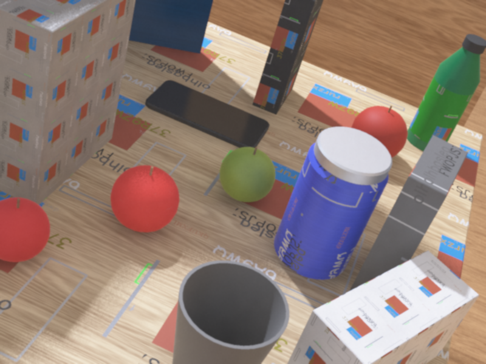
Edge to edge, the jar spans 82 millimetres.
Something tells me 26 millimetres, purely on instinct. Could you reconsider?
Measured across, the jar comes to 82 millimetres.
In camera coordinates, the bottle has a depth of 956 millimetres.
